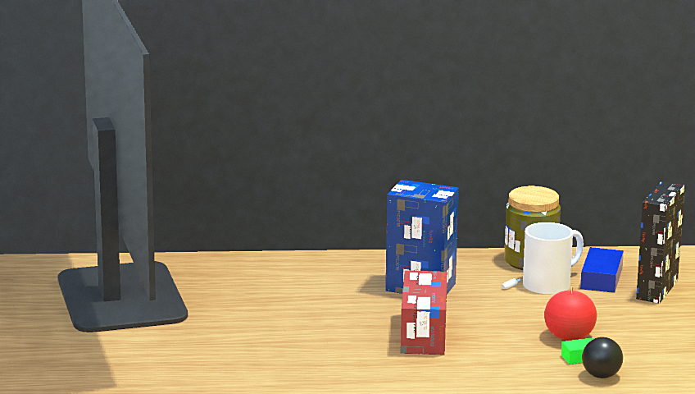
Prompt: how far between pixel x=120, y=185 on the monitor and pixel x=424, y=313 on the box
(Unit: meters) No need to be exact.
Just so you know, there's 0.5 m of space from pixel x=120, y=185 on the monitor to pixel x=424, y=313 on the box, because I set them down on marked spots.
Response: 0.5

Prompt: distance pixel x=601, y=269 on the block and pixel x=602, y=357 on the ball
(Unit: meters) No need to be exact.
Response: 0.3

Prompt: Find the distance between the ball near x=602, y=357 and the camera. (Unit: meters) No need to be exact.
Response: 3

